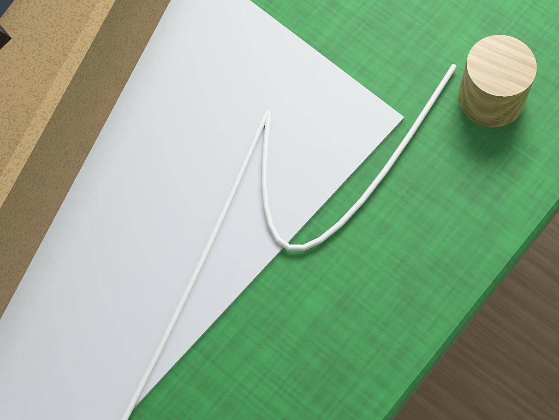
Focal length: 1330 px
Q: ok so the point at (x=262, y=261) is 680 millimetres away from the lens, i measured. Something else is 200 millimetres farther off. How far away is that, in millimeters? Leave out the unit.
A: 880
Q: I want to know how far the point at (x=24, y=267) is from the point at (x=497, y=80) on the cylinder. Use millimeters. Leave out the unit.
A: 260
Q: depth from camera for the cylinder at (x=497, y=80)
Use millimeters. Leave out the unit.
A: 682
